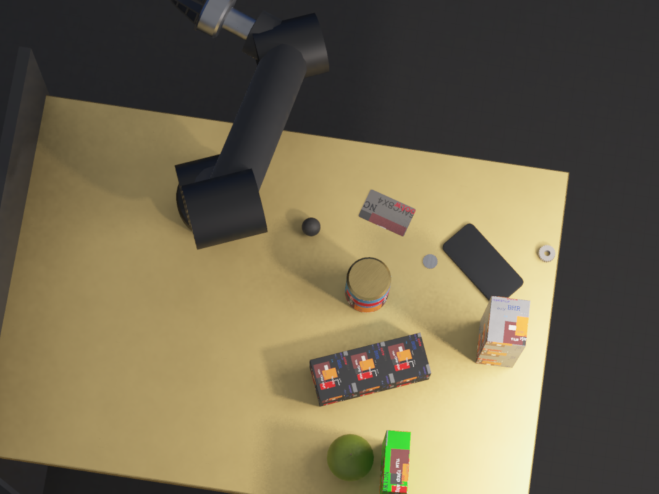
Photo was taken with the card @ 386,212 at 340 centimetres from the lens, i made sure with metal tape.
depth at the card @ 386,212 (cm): 340
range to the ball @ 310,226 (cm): 336
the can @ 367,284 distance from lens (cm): 326
